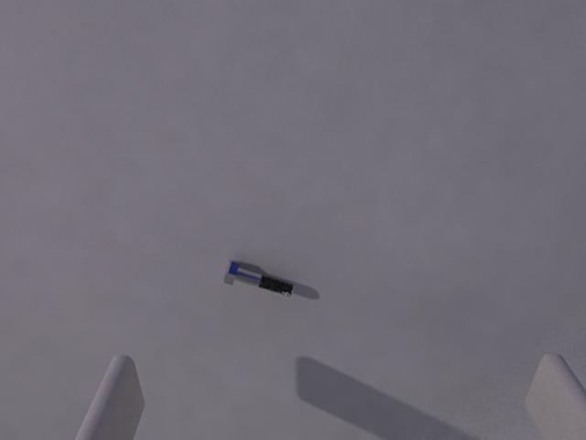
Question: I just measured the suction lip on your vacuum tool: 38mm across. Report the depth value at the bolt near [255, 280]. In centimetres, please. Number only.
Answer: 12.2

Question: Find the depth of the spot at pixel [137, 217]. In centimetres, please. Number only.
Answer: 11.8

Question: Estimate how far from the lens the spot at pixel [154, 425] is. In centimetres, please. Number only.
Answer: 16.2

